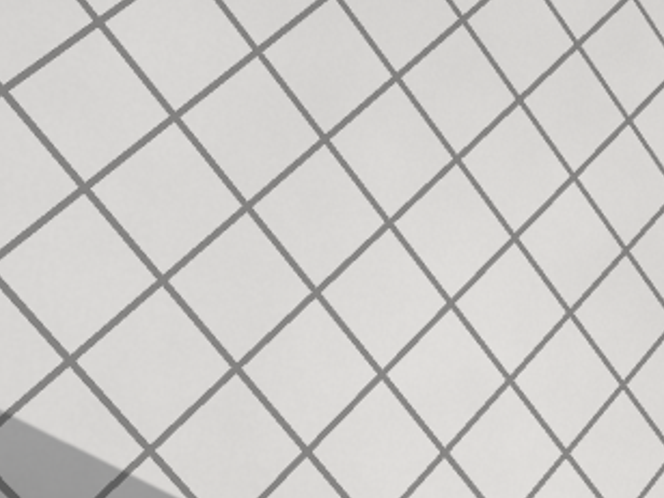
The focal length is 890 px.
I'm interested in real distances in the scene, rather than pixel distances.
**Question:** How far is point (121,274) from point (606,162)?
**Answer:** 3.7 inches

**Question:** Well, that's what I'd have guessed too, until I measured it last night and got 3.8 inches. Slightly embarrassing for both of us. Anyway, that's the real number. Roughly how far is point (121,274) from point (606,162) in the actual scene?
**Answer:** 3.8 inches

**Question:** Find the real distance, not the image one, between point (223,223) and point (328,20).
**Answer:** 1.6 inches

